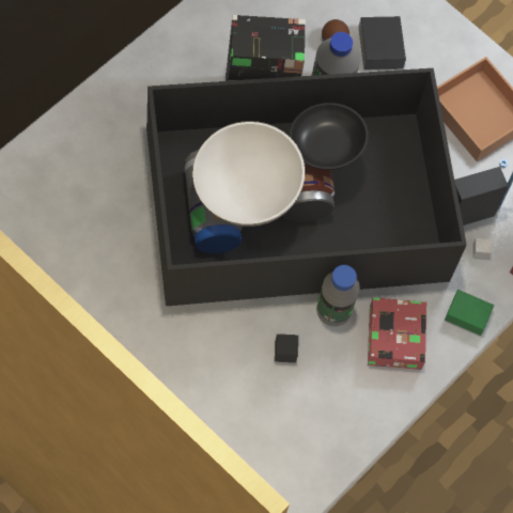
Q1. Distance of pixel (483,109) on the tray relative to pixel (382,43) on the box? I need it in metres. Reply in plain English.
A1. Close to 0.17 meters.

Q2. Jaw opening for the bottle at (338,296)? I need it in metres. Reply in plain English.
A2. Roughly 0.04 meters.

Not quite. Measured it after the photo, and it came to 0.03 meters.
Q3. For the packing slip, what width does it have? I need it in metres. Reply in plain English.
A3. The stated value is 0.03 meters.

